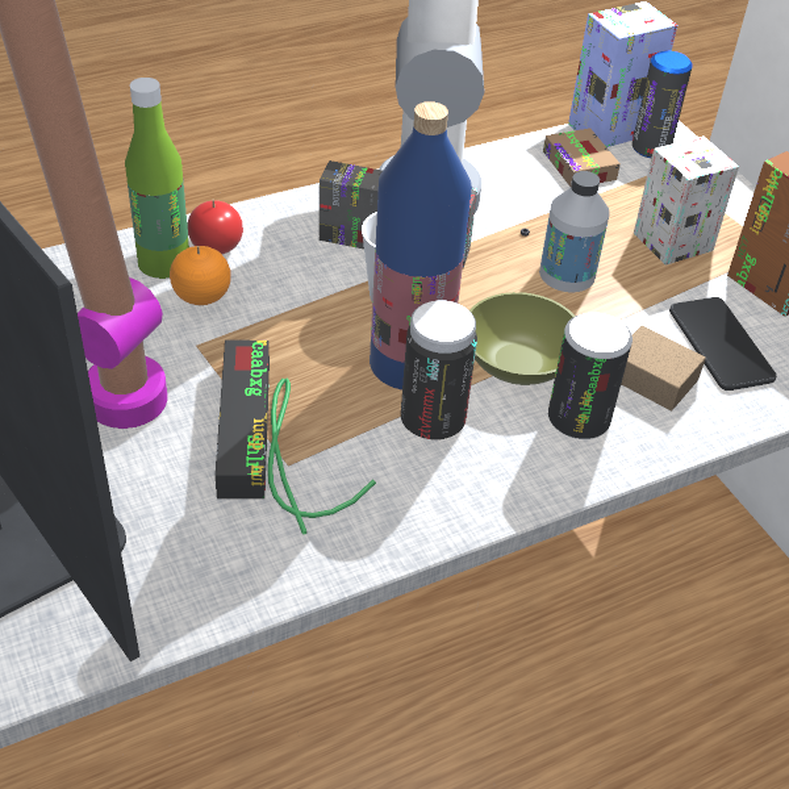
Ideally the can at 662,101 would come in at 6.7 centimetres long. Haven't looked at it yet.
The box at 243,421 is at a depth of 115.7 centimetres.
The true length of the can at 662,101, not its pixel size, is 14 centimetres.
